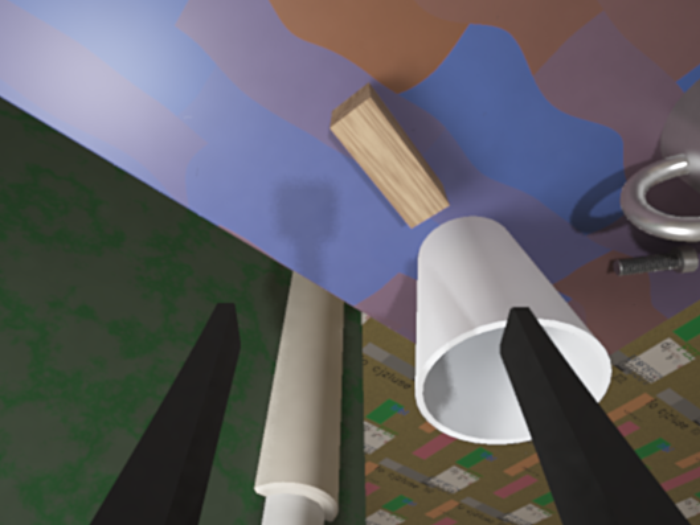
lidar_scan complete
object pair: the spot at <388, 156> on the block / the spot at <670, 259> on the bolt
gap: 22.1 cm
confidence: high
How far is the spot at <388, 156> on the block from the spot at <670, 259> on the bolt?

22.1 cm

